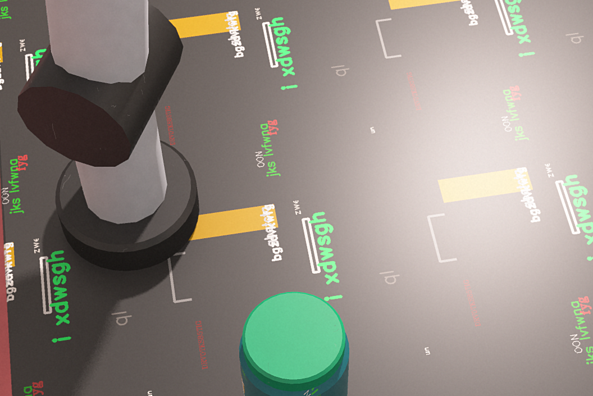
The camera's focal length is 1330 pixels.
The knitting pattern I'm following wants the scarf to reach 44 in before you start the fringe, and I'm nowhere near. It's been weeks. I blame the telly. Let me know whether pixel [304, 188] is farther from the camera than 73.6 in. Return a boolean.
false
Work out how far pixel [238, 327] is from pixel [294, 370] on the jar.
Looks like 5.9 in.
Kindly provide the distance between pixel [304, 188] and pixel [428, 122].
roughly 4.7 in
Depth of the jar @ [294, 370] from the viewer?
32.6 in, roughly.
